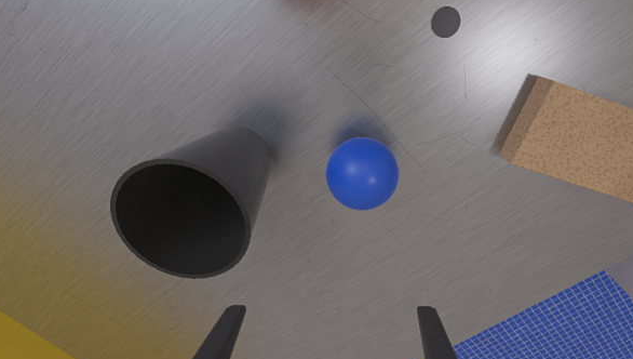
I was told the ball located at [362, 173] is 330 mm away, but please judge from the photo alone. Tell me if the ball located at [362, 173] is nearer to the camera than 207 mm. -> Nope
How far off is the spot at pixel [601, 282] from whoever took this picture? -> 1030 mm
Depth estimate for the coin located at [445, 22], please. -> 254 mm
